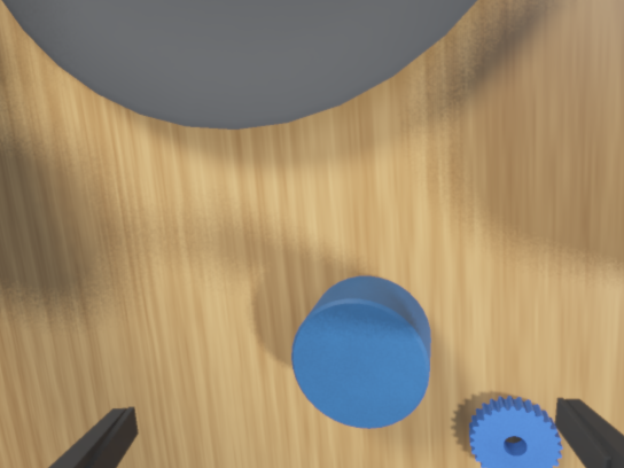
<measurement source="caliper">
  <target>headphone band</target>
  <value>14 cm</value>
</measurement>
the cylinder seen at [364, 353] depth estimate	14.8 cm
